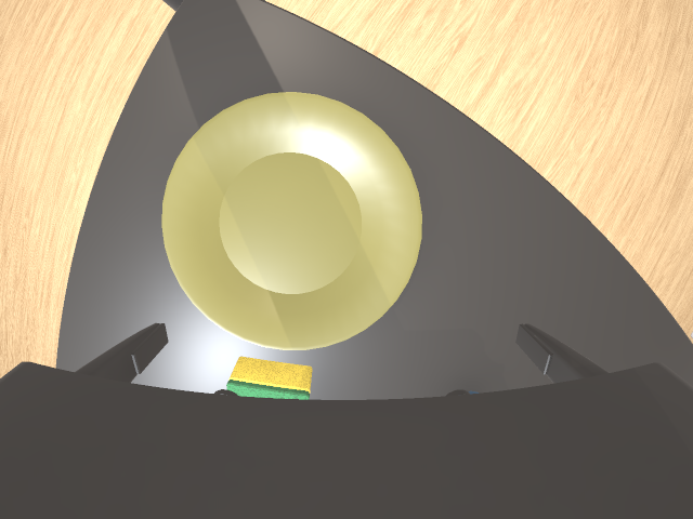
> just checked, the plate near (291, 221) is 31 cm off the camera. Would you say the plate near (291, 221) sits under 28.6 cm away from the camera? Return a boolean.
False
